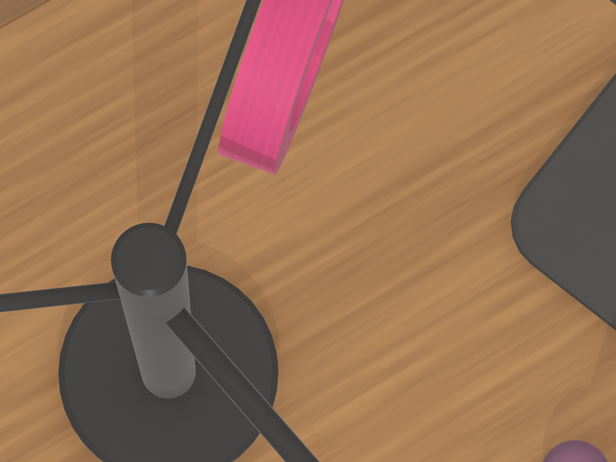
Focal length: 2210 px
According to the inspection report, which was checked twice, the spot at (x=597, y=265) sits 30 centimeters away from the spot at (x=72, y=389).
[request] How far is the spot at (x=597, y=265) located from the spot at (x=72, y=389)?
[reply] 30 centimeters
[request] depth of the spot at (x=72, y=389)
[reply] about 121 centimeters
